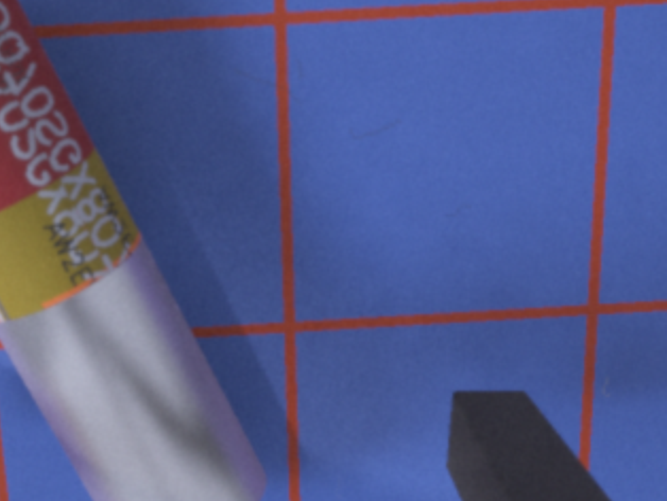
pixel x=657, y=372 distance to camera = 151 mm
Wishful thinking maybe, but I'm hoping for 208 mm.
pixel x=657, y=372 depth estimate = 151 mm
